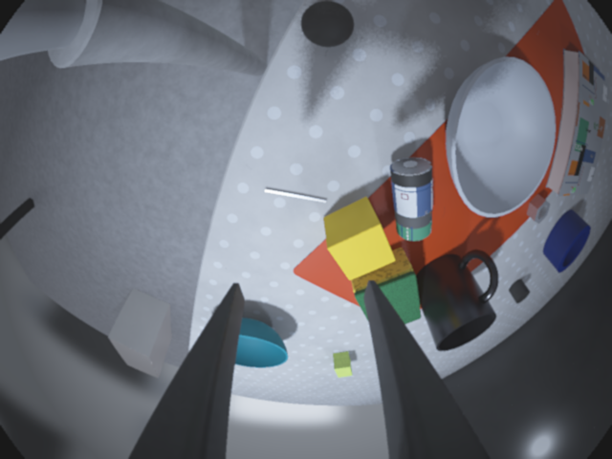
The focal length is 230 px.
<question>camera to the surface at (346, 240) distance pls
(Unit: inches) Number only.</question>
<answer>6.3</answer>
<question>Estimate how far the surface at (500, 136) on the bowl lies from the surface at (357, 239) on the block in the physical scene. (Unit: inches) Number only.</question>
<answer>6.8</answer>
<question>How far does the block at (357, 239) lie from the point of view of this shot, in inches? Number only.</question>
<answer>6.2</answer>
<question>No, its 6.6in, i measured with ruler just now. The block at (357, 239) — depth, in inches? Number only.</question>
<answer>6.6</answer>
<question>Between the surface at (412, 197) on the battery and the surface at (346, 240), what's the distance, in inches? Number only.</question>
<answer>2.4</answer>
